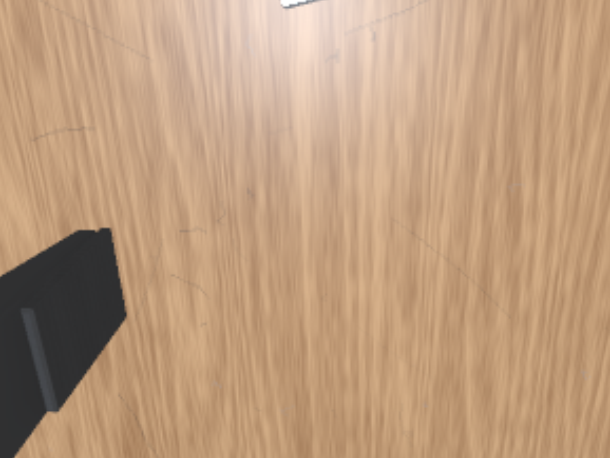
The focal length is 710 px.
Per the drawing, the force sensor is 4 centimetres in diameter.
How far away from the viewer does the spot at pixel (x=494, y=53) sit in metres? Approx. 0.194 metres
